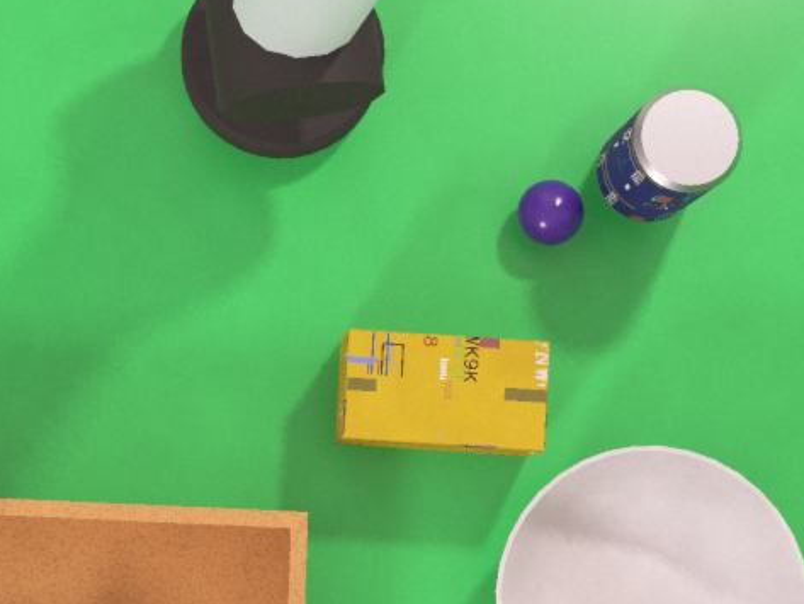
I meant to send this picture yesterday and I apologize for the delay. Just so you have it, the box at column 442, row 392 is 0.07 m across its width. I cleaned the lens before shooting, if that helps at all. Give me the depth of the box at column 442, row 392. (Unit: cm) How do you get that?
Real span: about 7.0 cm (as stated)
Endpoints: (439, 450), (446, 335)
Span in the image = sqrt((446 - 439)^2 + (450 - 335)^2) = 115 px
Focal length: about 2110 px
Depth = focal length * real span / span in the image = 2110 * 7.0 / 115 = 128.4 cm
